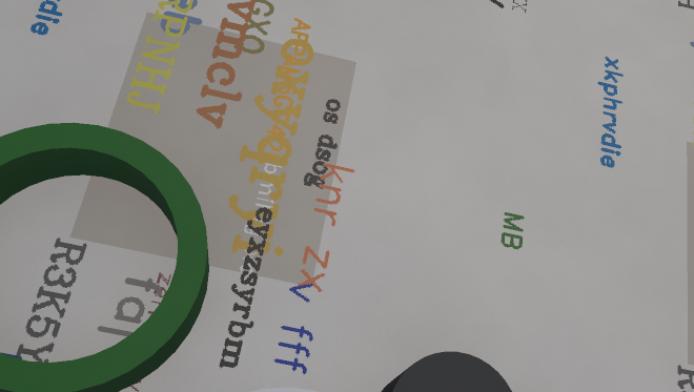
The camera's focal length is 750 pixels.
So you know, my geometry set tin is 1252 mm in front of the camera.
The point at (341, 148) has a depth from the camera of 315 mm.
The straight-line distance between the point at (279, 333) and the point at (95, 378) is 67 mm.
